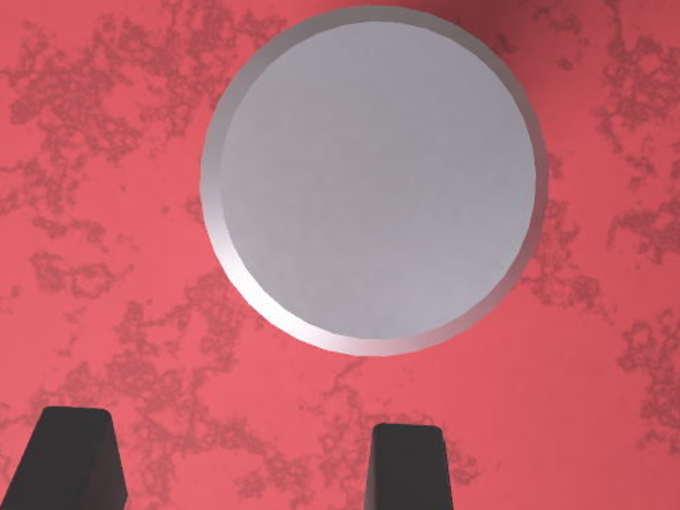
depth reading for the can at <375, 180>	13.2 centimeters
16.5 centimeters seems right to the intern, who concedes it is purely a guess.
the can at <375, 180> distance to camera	13.2 centimeters
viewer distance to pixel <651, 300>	26.6 centimeters
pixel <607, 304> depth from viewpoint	26.5 centimeters
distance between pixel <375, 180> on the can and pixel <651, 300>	17.3 centimeters
